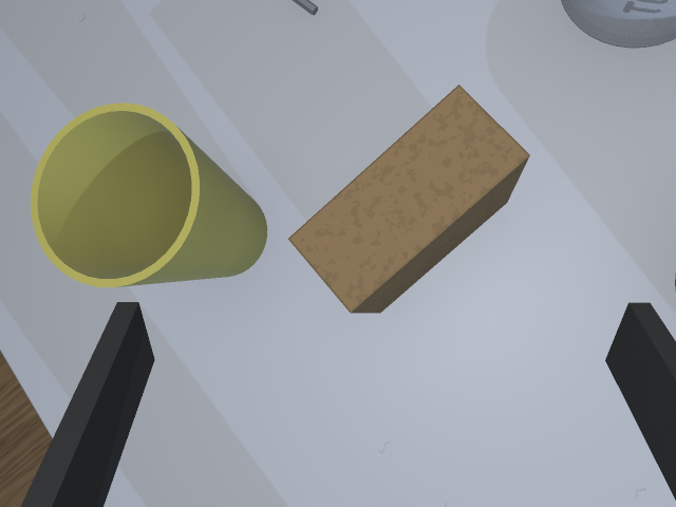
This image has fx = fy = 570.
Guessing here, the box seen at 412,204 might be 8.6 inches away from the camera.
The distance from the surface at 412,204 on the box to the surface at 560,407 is 5.3 inches.
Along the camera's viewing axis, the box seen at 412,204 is 7.9 inches out.
